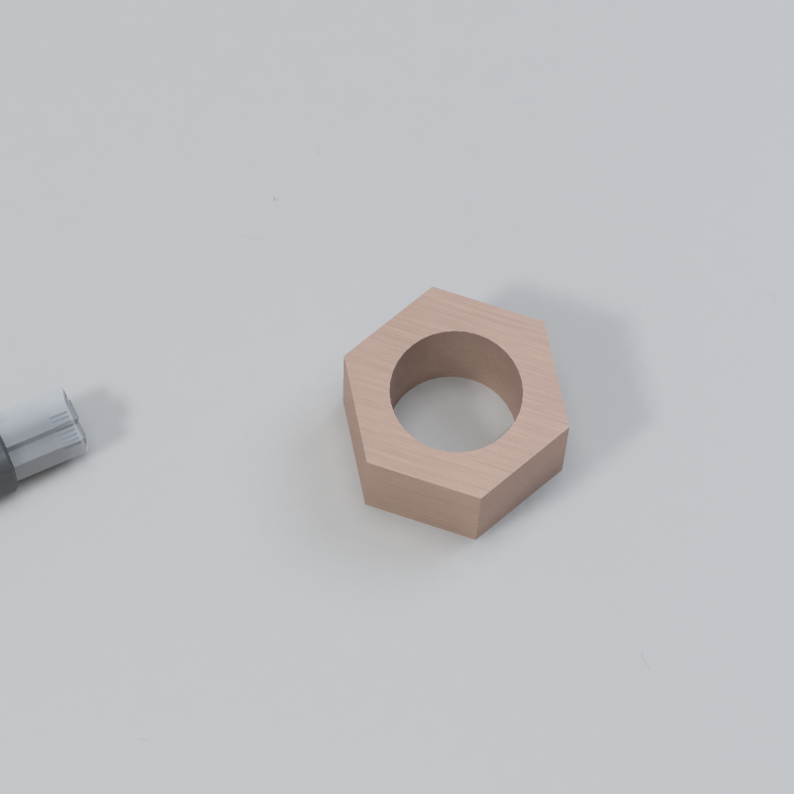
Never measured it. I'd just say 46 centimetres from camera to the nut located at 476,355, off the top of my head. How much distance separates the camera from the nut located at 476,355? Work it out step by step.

True span ≈ 4.0 cm
Edge pixels: (351, 435), (559, 391)
Span in the image = √((559 - 351)² + (435 - 391)²) = 213 px
Focal length ≈ 3450 px
Depth = focal length × true span / span in the image = 3450 × 4.0 / 213 = 64.8 cm
